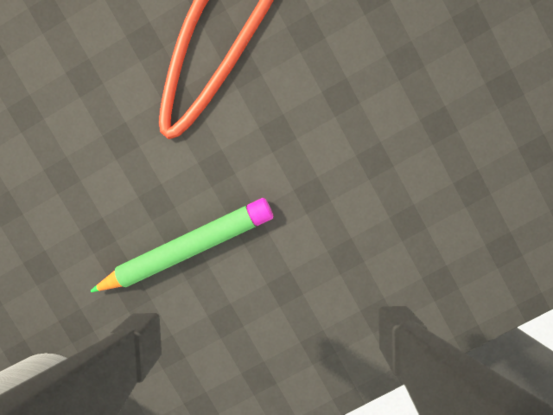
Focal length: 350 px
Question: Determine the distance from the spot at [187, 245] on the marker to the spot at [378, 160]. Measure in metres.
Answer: 0.119m.

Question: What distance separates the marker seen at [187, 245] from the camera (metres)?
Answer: 0.198m.

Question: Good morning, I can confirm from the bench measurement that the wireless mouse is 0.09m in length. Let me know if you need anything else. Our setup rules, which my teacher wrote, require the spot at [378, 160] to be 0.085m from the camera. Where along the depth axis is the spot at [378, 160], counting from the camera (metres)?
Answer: 0.202m.

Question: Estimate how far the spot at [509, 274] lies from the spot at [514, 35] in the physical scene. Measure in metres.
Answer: 0.136m.

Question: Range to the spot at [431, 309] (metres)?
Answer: 0.208m.

